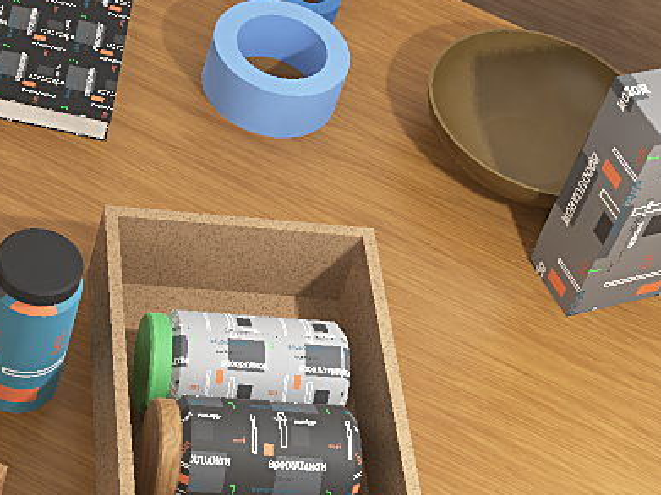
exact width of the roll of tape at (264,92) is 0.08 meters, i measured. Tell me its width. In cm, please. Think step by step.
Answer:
Real size = 8.0 cm (given)
Answer: 8.0 cm
